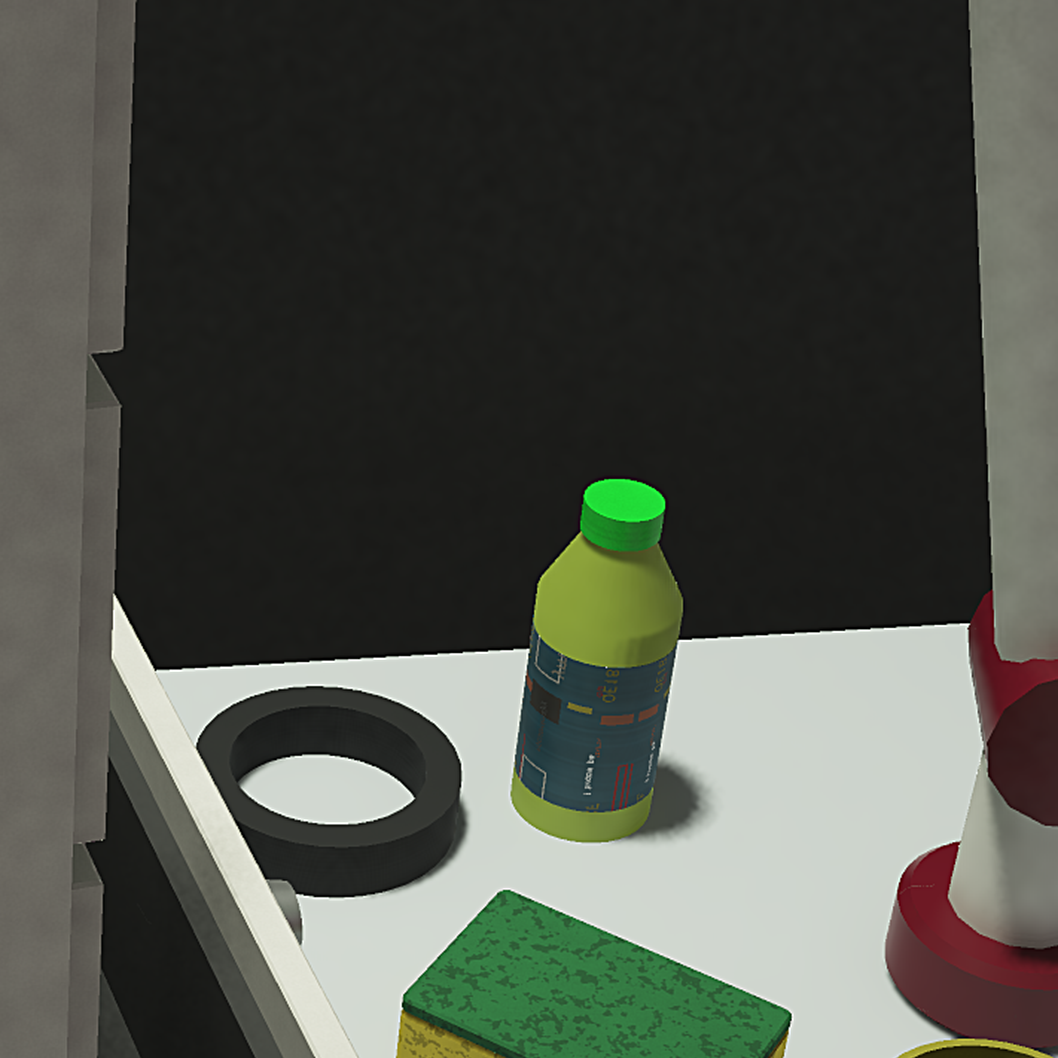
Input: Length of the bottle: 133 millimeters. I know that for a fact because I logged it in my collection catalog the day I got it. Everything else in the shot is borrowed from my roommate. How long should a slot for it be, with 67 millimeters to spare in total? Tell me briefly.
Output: That would be 200 millimeters.
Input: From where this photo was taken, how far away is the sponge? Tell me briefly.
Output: 870 millimeters.
